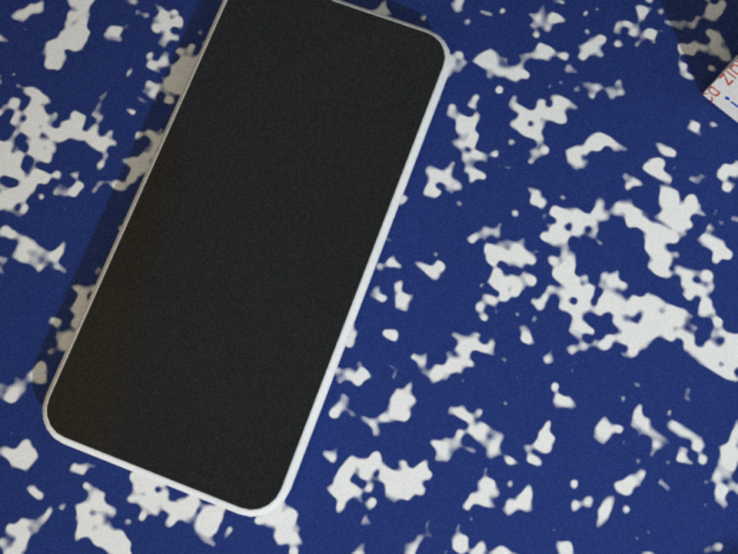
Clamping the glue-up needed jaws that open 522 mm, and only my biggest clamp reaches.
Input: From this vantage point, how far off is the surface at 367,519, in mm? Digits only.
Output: 208
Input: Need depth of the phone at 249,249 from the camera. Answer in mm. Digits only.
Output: 215
